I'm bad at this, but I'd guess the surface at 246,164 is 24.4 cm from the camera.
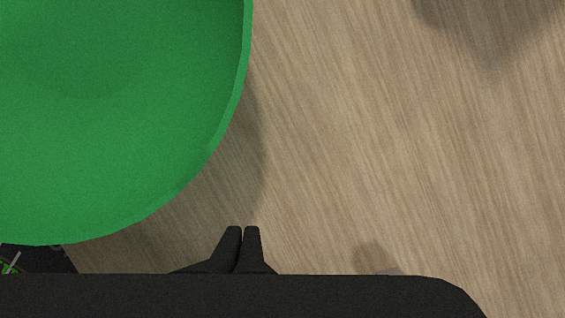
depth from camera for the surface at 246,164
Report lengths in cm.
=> 18.9 cm
